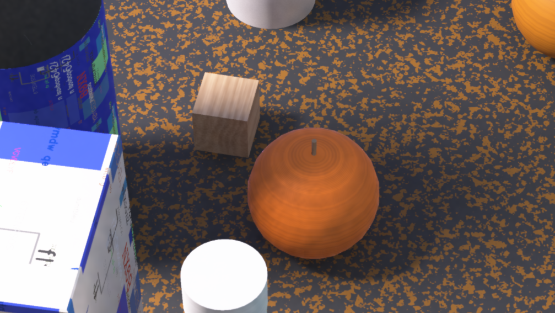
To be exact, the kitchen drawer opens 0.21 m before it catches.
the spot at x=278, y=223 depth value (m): 0.79
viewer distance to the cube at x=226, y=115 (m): 0.85
